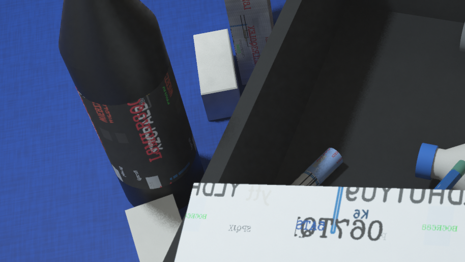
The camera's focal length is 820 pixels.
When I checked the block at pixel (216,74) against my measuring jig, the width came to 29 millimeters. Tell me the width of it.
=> It's 29 millimeters.
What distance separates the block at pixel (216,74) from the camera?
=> The camera is 640 millimeters from the block at pixel (216,74).
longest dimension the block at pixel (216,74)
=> 73 millimeters end to end.
